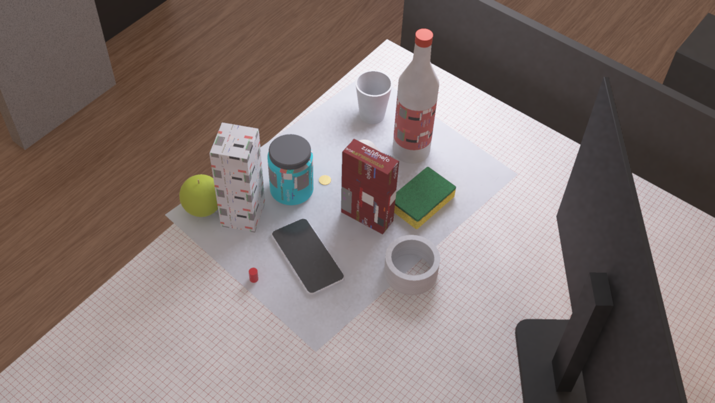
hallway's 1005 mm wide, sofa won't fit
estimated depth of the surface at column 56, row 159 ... 2911 mm
